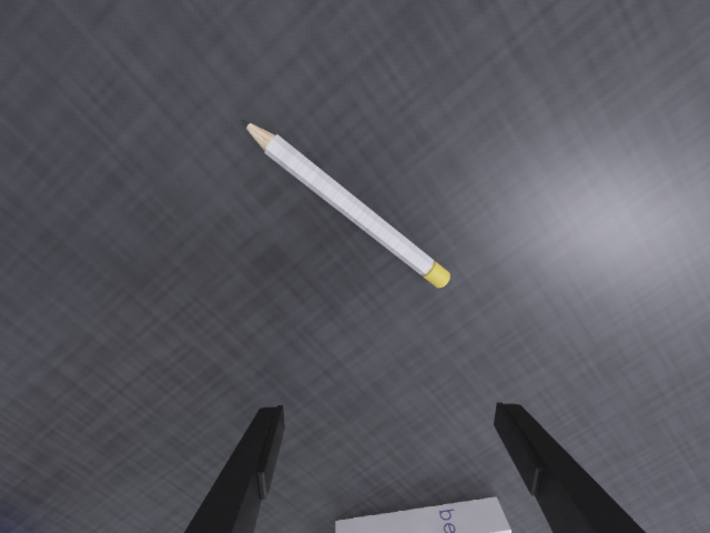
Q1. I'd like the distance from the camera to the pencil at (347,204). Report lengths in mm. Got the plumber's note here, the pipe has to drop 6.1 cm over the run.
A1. 135 millimeters.

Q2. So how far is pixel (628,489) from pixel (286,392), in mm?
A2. 220 millimeters.

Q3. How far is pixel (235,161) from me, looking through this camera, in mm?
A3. 136 millimeters.

